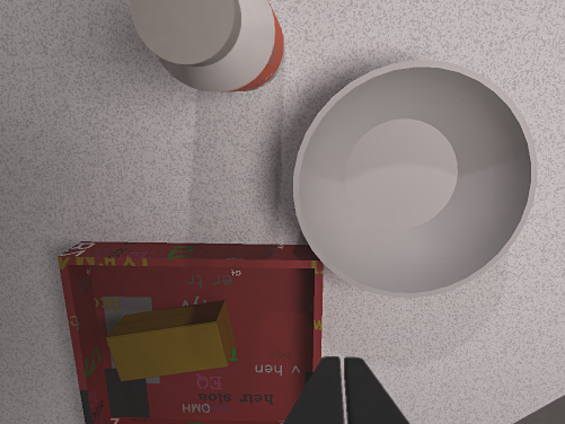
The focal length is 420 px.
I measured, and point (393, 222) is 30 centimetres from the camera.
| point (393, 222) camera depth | 30 centimetres |
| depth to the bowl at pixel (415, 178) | 29 centimetres |
